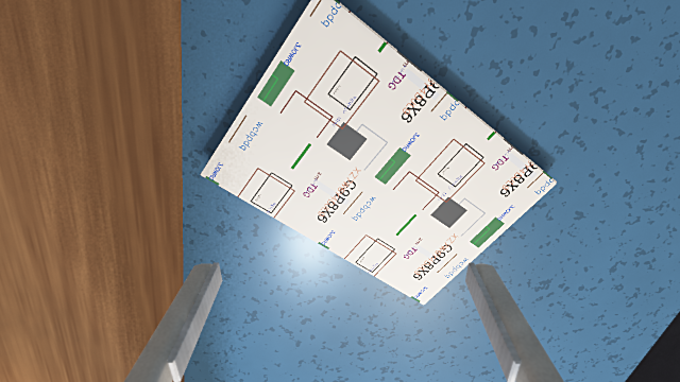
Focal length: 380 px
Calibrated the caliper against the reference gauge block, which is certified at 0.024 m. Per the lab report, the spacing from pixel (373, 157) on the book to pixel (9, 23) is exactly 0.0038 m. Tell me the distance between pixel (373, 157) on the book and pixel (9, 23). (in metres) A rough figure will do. Roughly 0.22 m. The 0.0038 m figure must have the wrong number or unit.
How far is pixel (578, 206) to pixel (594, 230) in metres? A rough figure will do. about 0.03 m
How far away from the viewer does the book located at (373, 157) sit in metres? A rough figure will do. about 0.24 m
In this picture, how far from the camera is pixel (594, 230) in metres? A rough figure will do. about 0.29 m
